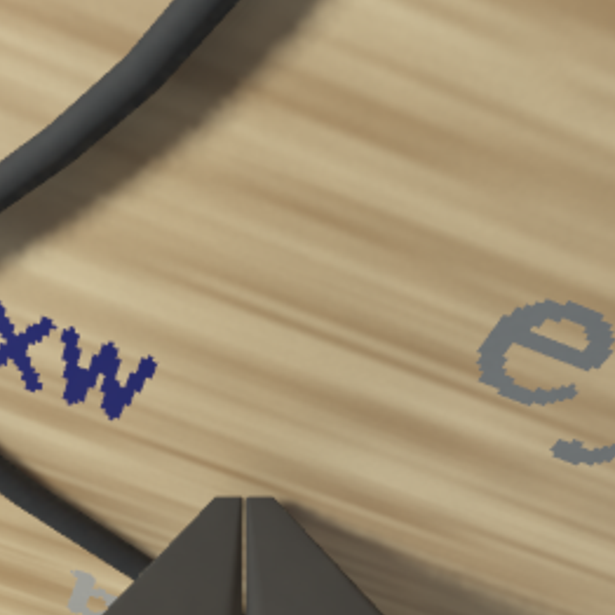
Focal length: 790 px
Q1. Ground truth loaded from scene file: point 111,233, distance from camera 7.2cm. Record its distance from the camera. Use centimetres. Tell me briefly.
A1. You said it's 7.2cm.

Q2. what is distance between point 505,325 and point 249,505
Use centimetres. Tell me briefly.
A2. It comes to 3.4cm.

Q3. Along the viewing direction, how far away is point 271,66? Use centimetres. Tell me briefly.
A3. It's 6.3cm away.

